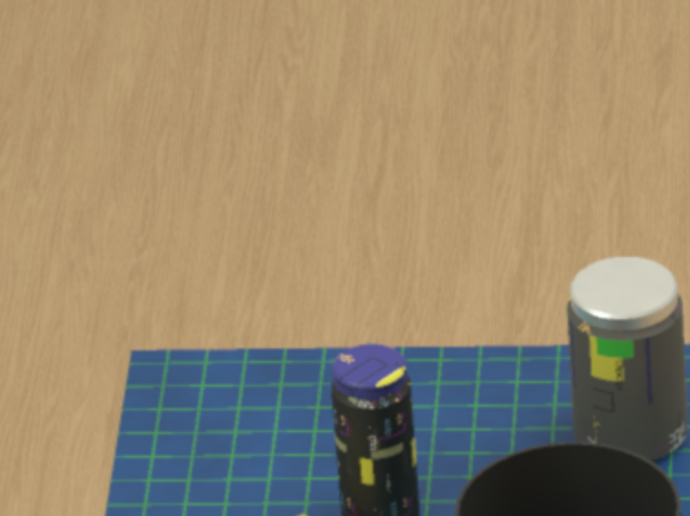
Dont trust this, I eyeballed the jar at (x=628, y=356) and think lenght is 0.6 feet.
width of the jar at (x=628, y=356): 0.3 feet
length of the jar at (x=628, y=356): 0.5 feet
